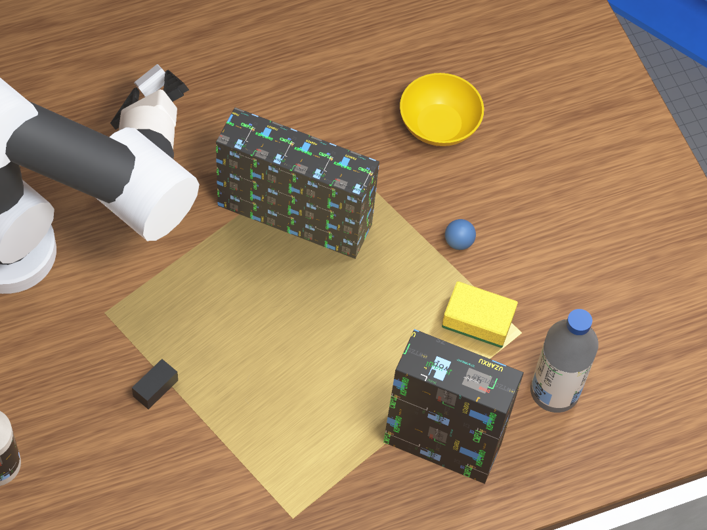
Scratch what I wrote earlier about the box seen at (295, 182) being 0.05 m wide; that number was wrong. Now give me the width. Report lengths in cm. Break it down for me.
Depth ~ 237.5 cm
Edges: (216, 152), (373, 212)
Size in pixels = sqrt((373 - 216)**2 + (212 - 152)**2) = 168 px
Focal length ~ 1770 px
Physical size = depth * size in pixels / focal length = 237.5 * 168 / 1770 = 22.5 cm
